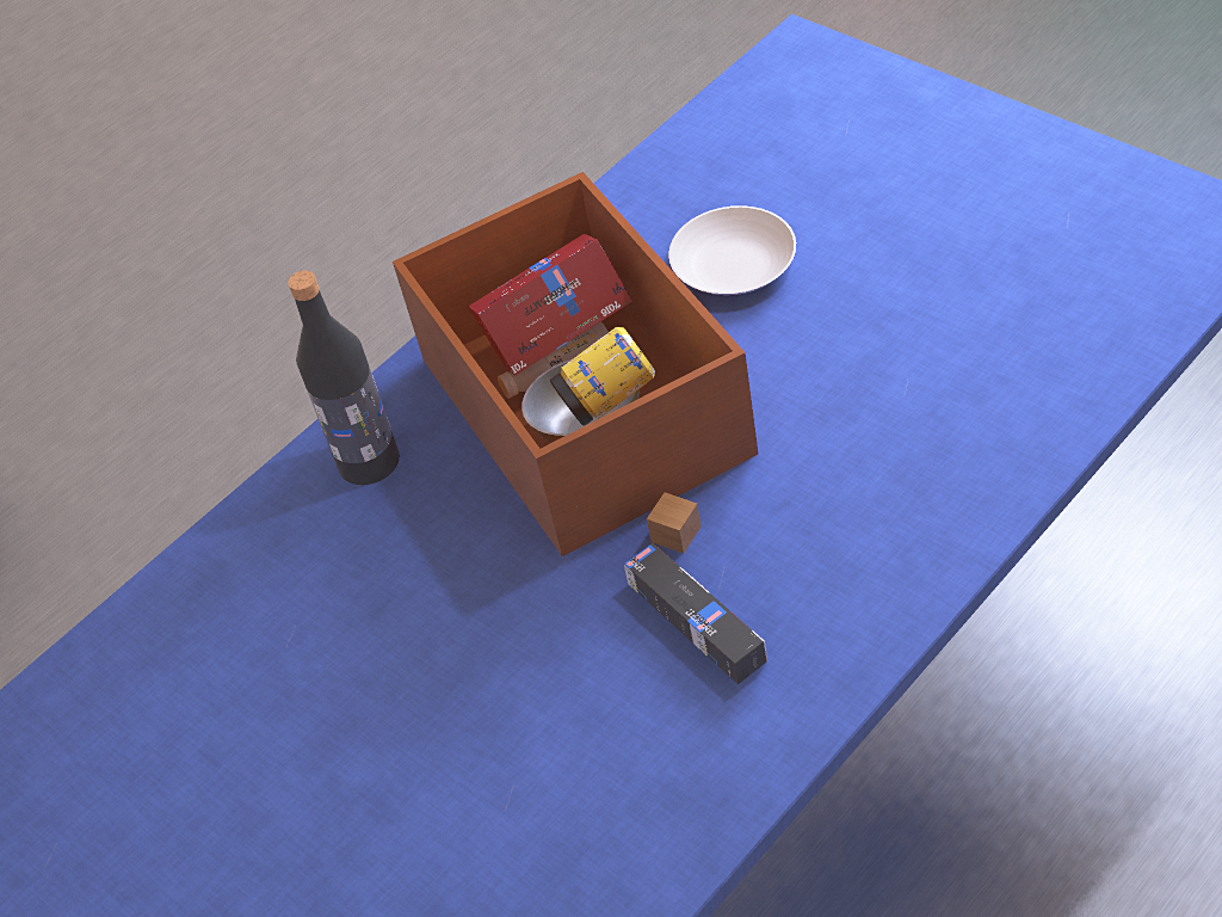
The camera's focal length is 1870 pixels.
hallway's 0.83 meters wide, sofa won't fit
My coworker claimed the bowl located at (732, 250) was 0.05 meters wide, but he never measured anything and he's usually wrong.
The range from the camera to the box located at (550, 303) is 2.19 meters.
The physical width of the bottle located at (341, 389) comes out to 0.07 meters.
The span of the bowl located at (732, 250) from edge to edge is 0.16 meters.
